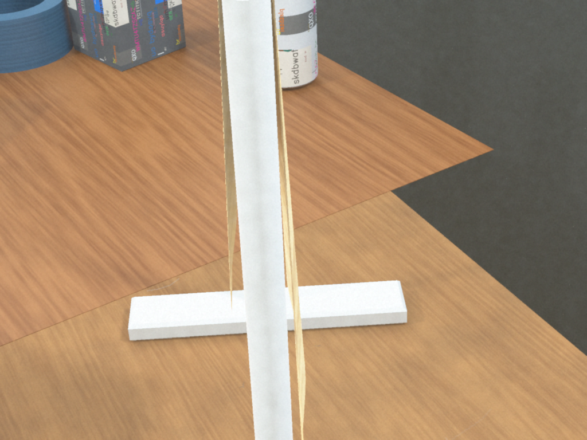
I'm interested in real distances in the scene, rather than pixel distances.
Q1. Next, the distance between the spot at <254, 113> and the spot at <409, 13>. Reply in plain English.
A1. 119.2 cm

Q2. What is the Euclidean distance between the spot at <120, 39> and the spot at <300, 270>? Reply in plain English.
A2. Around 34.3 cm.

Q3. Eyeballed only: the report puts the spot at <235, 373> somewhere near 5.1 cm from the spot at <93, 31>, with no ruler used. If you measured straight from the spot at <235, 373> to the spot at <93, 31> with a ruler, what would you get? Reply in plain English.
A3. That's roughly 45.2 cm.

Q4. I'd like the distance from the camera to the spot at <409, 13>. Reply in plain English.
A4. Around 133.8 cm.

